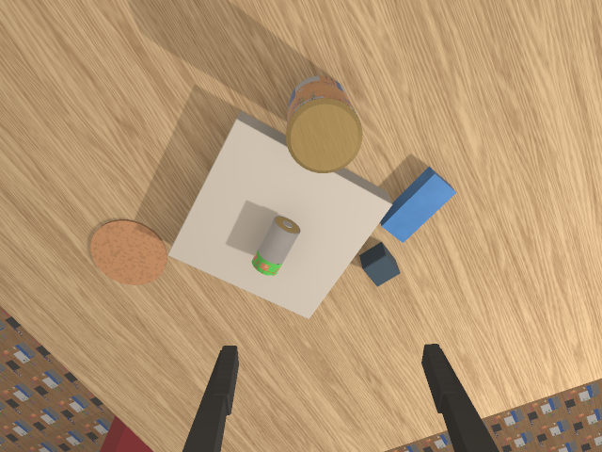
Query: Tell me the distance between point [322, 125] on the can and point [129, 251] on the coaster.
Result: 32.7 centimetres
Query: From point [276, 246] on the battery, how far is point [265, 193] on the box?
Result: 6 centimetres
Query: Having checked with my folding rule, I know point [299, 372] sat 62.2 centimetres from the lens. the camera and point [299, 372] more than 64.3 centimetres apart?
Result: No
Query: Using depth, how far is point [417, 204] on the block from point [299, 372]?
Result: 29.6 centimetres
